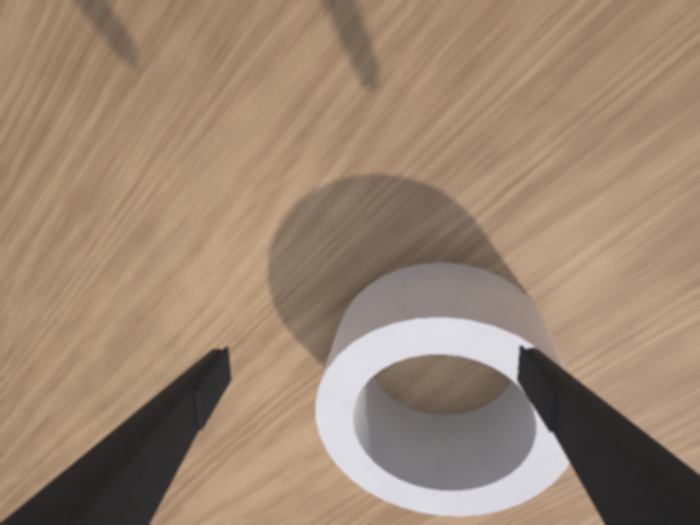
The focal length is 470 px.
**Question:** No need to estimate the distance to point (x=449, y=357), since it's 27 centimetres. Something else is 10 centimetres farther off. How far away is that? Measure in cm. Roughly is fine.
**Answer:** 37 centimetres

